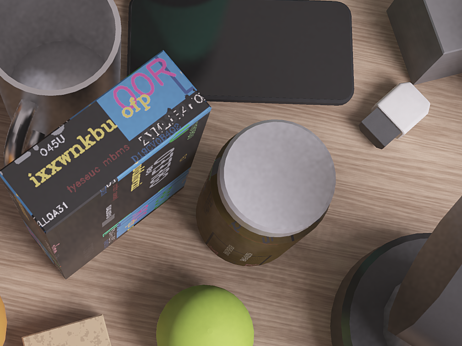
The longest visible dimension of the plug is 1.8 inches.
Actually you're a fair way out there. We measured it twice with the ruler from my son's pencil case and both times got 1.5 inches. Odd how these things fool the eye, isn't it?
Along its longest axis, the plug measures 1.5 inches.
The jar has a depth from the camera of 15.1 inches.
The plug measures 0.9 inches across.
